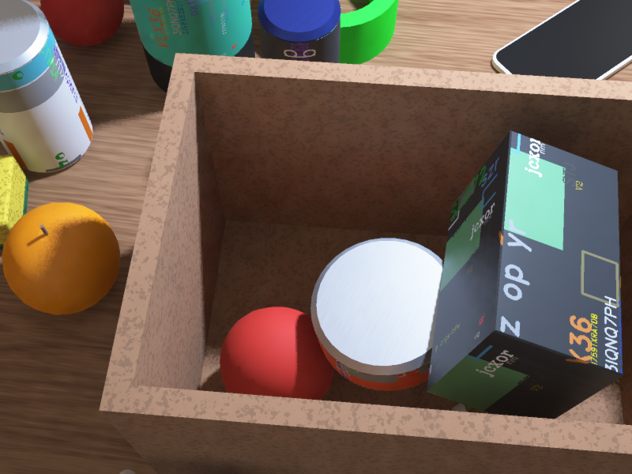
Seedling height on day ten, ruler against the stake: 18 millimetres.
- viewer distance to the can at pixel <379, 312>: 435 millimetres
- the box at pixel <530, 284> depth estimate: 356 millimetres
